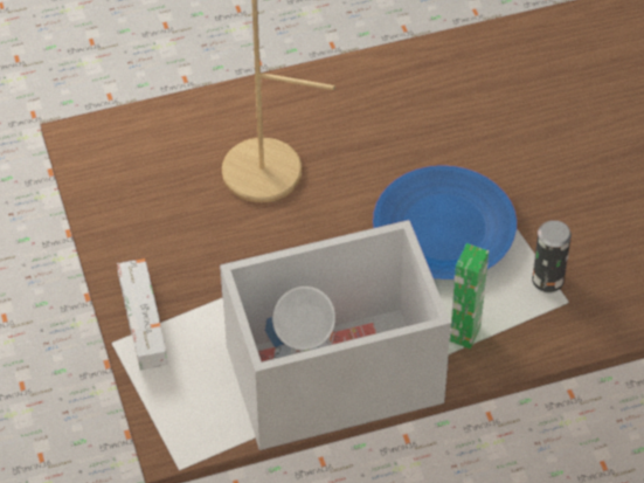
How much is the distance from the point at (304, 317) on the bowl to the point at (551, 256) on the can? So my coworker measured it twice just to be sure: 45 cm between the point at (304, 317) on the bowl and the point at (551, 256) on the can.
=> You said it's 45 cm.
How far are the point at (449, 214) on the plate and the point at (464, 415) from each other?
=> 87 cm
